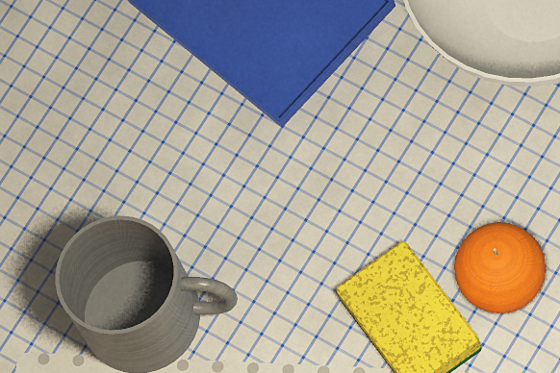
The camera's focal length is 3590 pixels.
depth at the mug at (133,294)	2.73m
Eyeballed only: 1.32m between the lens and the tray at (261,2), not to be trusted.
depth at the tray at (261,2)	2.8m
